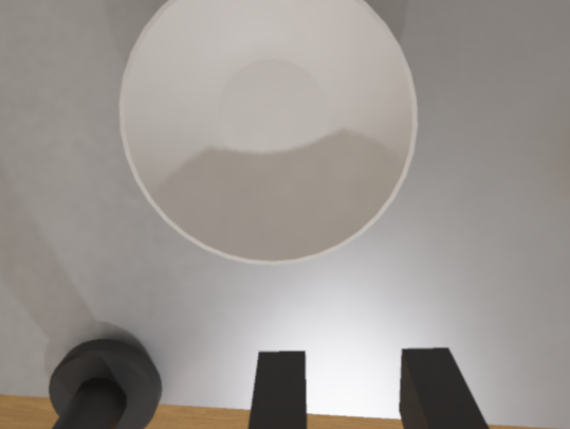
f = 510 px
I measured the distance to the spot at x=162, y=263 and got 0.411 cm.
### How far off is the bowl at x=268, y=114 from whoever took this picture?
0.367m

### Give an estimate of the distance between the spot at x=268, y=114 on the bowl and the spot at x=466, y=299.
0.215m

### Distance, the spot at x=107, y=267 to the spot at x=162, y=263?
0.044m

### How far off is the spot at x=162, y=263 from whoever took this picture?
About 0.411m, going by the photo. Is 0.411 cm a typo?

